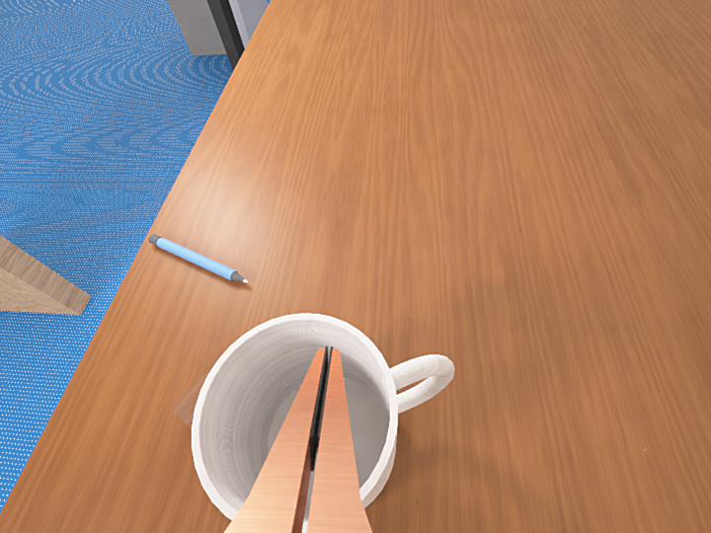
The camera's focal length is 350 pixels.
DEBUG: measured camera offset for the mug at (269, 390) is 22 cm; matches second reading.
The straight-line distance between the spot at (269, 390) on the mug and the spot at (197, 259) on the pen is 15.9 cm.
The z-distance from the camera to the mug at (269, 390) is 22 cm.
